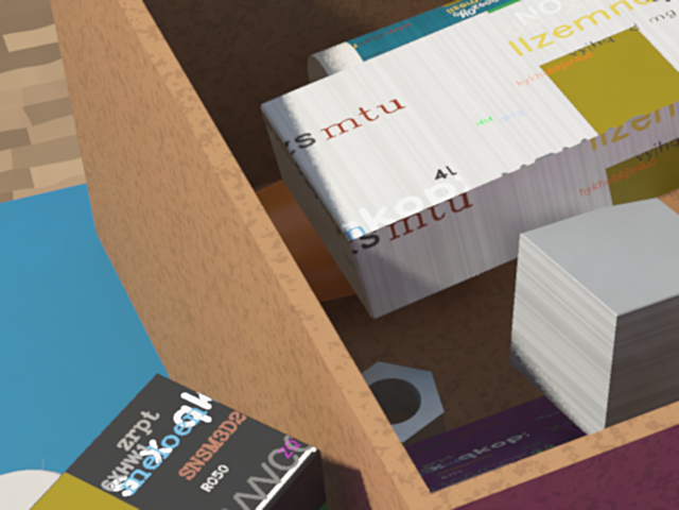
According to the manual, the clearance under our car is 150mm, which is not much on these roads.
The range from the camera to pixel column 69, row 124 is 2114mm.
